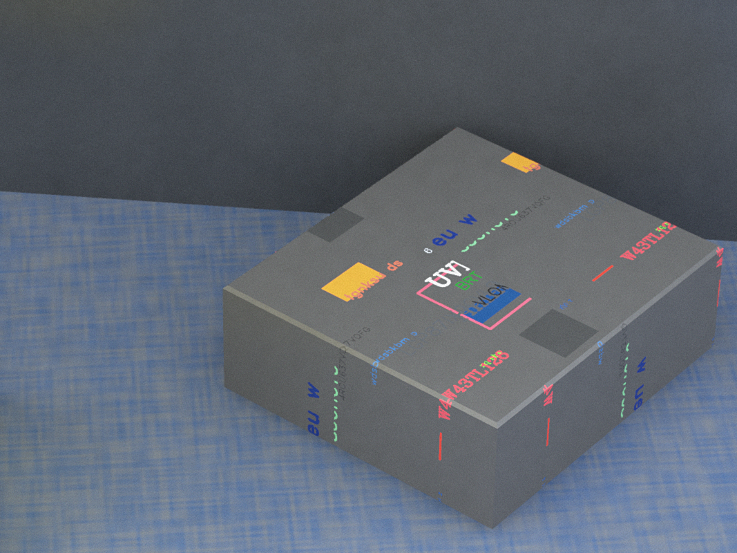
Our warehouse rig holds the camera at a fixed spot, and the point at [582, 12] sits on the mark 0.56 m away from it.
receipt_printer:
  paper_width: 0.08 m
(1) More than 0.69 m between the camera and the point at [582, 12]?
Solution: no
